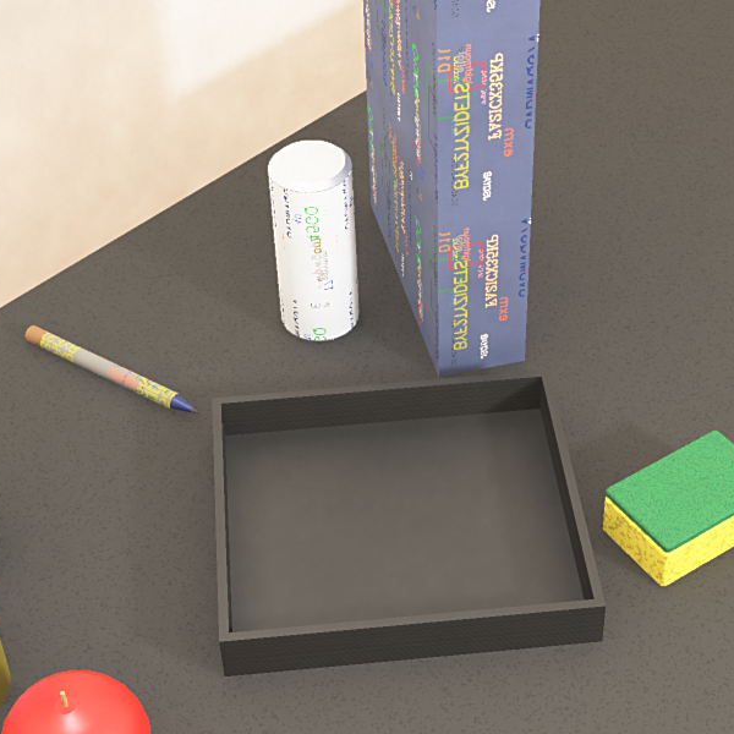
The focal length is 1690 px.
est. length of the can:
13.9 cm.
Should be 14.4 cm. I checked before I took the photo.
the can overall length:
14.4 cm.
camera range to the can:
112.2 cm.
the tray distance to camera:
106 cm.
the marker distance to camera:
115.9 cm.
